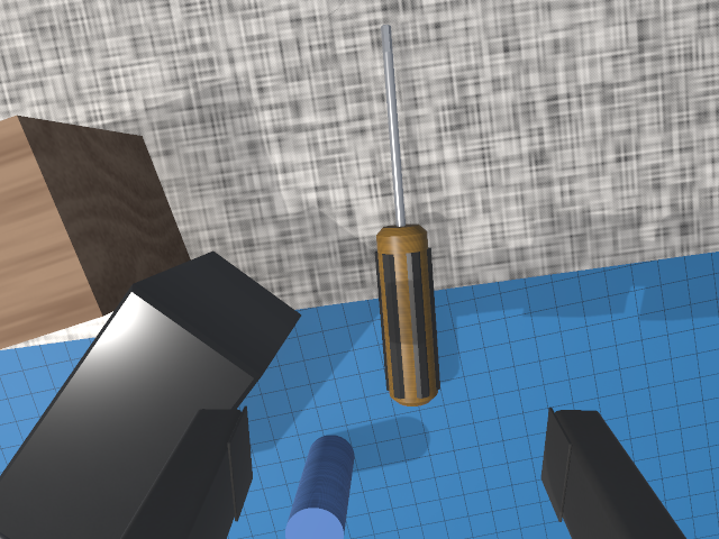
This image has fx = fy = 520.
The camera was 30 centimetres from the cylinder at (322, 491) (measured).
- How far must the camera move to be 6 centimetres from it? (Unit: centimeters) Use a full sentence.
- That would be 24 centimetres.
